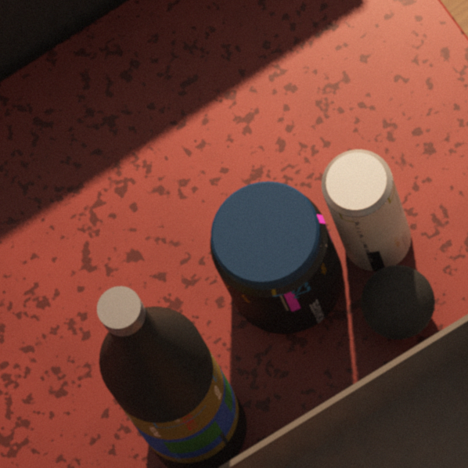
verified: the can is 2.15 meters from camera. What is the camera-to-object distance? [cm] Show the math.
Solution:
Distance from the camera ≈ 215.0 cm, as given
So the depth is 215.0 cm.
